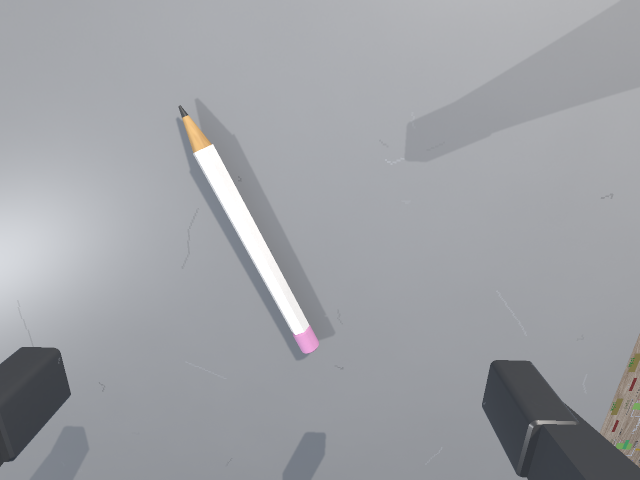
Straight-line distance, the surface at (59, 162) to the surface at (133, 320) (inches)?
3 in
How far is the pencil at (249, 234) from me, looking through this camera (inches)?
6 in
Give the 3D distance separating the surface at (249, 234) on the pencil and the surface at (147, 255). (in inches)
2 in
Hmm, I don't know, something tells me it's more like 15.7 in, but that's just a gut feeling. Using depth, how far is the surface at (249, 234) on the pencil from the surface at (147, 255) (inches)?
2 in
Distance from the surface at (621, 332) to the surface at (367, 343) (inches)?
4.5 in
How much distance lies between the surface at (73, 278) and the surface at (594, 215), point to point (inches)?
8.9 in
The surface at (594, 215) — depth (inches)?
6 in
